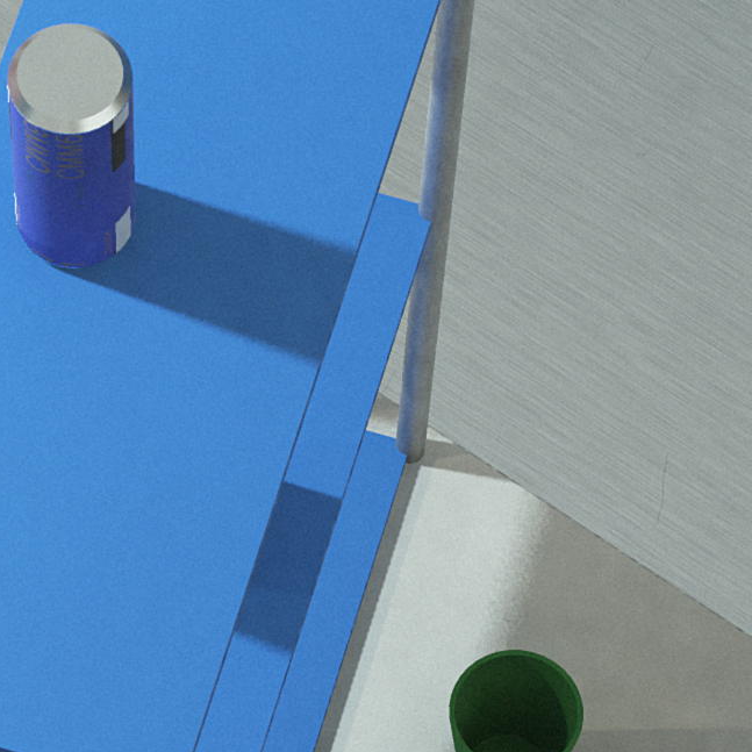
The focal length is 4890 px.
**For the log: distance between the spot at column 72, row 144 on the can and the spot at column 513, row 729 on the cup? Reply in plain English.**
Roughly 0.73m in a straight line.

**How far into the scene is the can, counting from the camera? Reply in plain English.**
Its depth is about 2.06m.

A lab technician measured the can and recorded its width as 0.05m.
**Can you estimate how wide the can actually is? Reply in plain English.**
0.05m wide.

